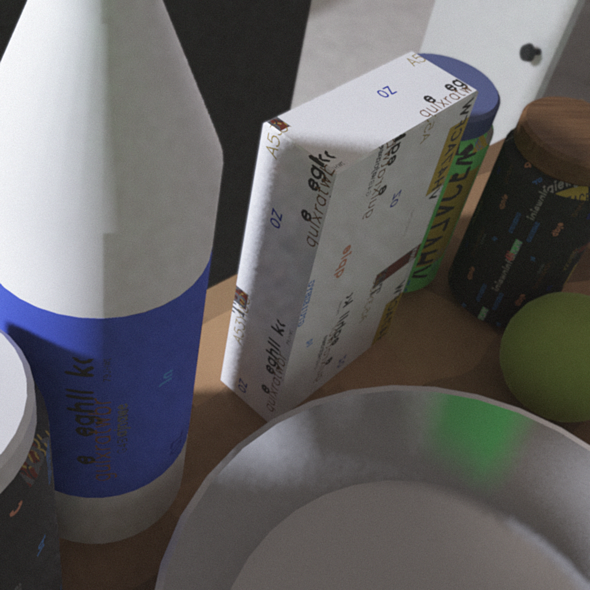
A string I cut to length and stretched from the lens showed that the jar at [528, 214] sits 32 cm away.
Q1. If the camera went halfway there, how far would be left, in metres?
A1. 0.16

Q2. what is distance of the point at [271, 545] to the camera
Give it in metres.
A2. 0.276

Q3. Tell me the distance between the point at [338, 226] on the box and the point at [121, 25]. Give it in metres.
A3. 0.106

